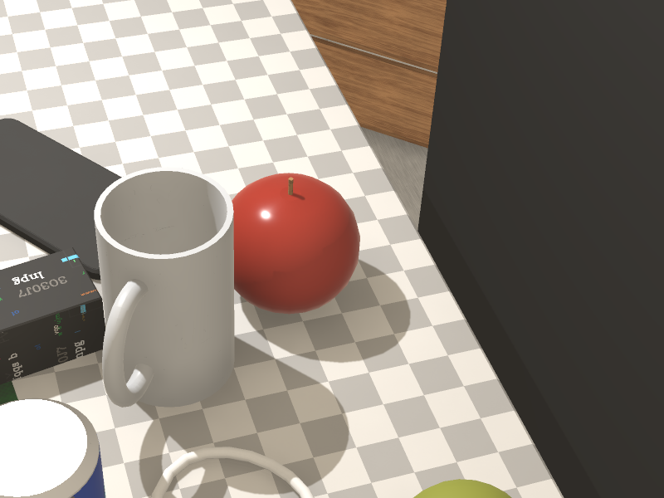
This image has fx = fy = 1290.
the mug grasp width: 6.4cm.
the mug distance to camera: 60.3cm.
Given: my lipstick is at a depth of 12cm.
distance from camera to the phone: 76.6cm.
